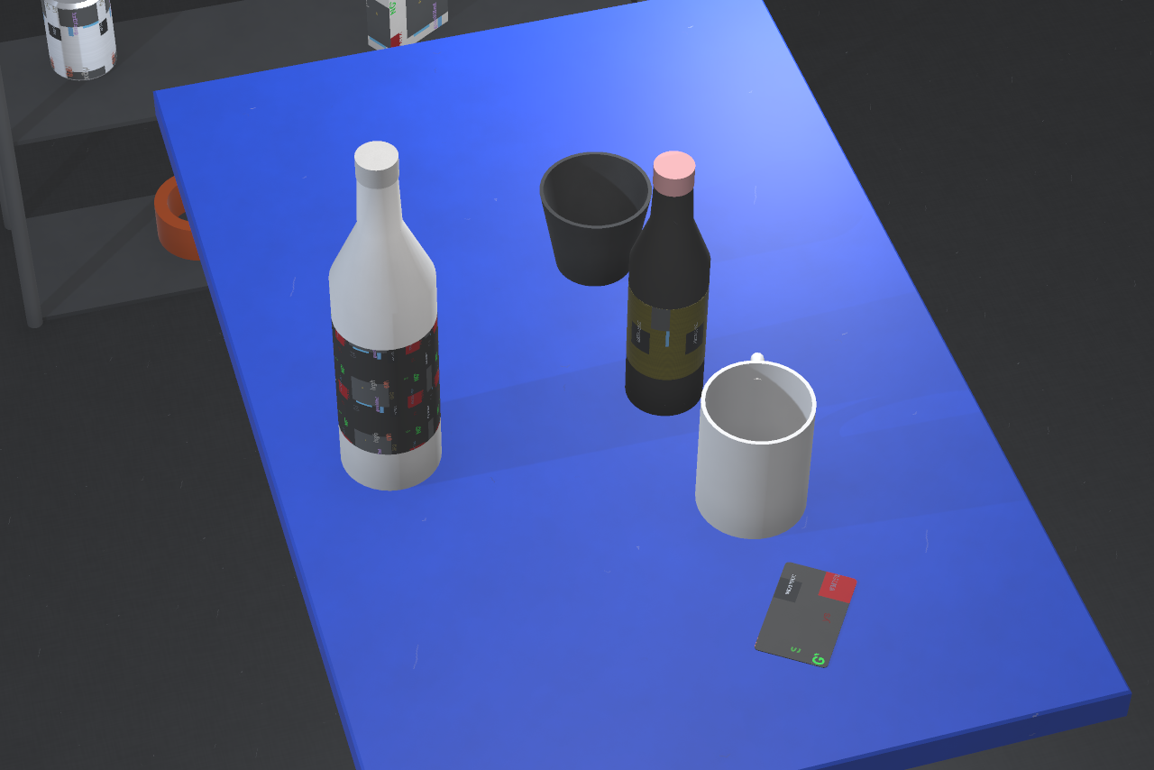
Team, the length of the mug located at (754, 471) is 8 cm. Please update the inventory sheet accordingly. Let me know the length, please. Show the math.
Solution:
Actual size = 8.0 cm (from the question)
No estimate is needed, so the answer is 8.0 cm.
